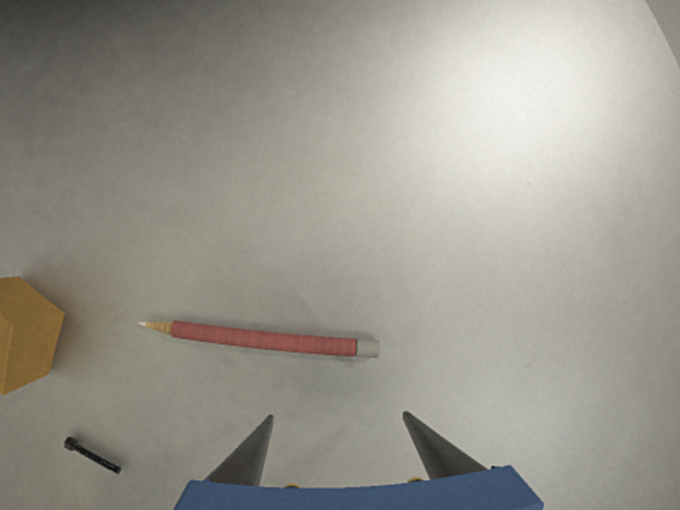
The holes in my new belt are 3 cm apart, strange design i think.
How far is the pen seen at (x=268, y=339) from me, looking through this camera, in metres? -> 0.174 meters
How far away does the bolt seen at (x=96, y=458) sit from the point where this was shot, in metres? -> 0.168 meters
